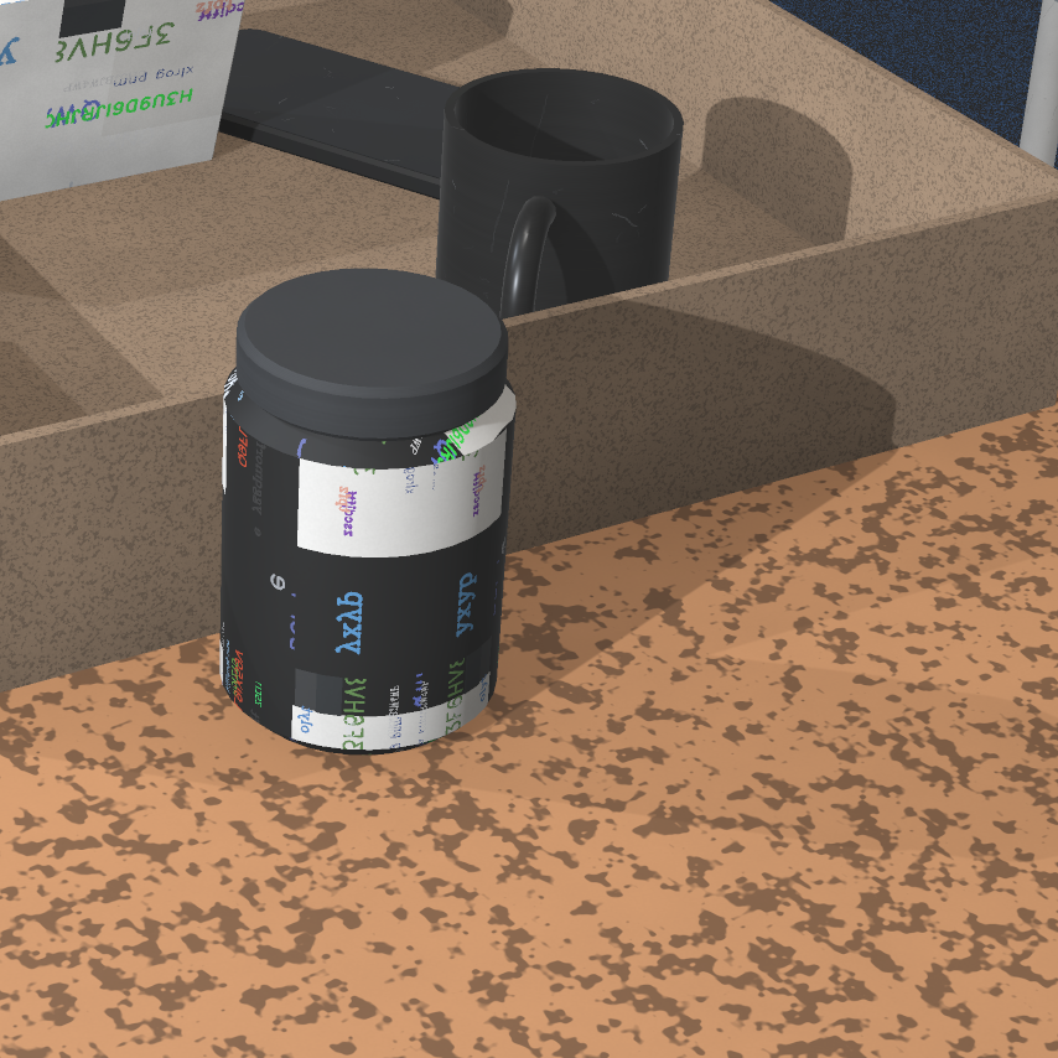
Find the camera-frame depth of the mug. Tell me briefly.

The depth is 92.7 centimetres.

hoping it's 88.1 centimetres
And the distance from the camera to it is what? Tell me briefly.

92.7 centimetres.

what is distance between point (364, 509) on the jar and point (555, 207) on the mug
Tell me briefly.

It's about 19.9 centimetres.

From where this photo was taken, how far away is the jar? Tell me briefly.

Looks like 75.9 centimetres.

